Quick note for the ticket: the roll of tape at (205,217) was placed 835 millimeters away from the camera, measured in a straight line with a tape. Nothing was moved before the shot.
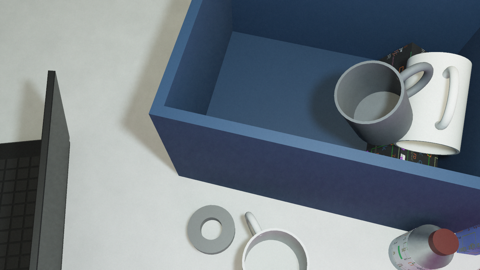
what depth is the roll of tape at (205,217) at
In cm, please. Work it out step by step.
Depth ≈ 83.5 cm (your figure)
No estimate is needed, so the answer is 83.5 cm.
